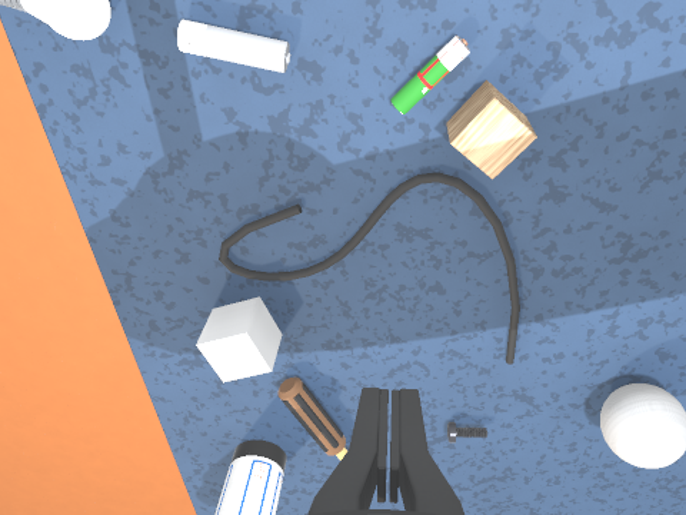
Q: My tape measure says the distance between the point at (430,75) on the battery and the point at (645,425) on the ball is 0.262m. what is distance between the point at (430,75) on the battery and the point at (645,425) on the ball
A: 0.262m
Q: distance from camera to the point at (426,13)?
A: 0.244m
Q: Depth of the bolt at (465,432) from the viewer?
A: 0.399m
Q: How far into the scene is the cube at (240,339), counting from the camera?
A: 0.328m
